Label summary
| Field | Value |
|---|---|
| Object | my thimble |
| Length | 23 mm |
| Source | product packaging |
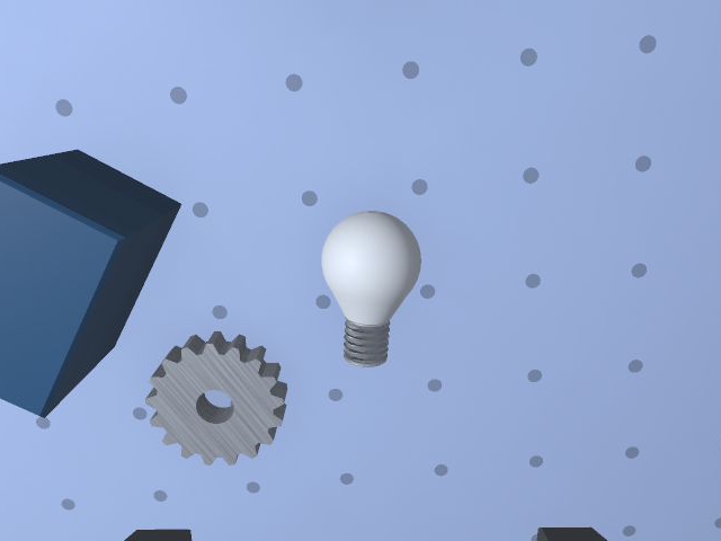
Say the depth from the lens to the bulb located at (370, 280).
About 132 mm.
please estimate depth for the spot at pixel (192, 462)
176 mm from the camera.
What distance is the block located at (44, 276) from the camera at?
Somewhere near 117 mm.
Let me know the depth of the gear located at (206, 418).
The camera is 163 mm from the gear located at (206, 418).
